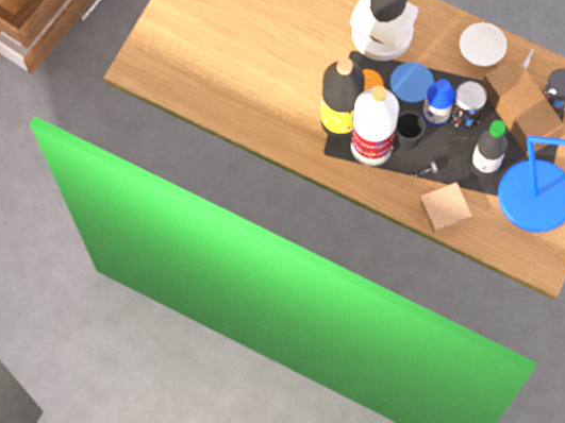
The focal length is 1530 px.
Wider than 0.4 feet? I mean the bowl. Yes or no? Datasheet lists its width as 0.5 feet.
Yes.
